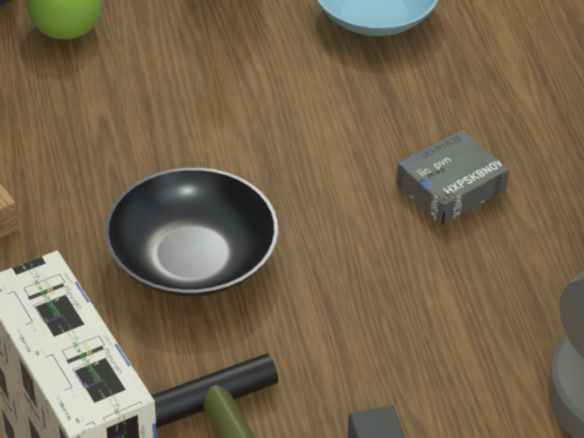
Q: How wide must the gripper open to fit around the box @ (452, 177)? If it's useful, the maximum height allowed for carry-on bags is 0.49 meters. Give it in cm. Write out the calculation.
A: Depth ≈ 154.4 cm
Edges: (413, 197), (490, 155)
Size in the image = √((490 - 413)² + (197 - 155)²) = 88 px
Focal length ≈ 1670 px
True size = depth × size in the image / focal length = 154.4 × 88 / 1670 = 8.1 cm
